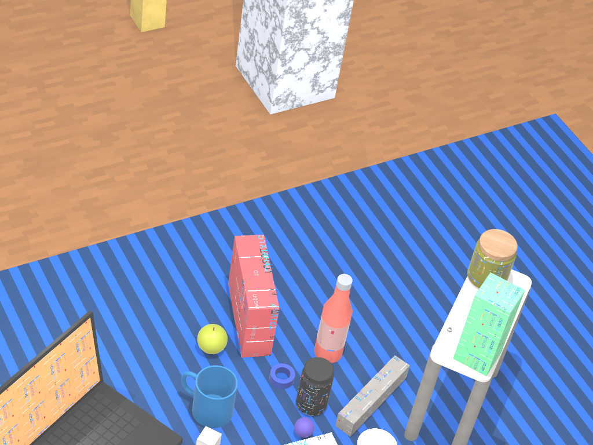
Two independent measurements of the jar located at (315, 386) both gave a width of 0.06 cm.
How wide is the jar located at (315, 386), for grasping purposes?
That 0.06 cm doesn't fit this picture. I'd estimate 0.06 metres.
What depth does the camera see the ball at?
It's 2.62 metres away.
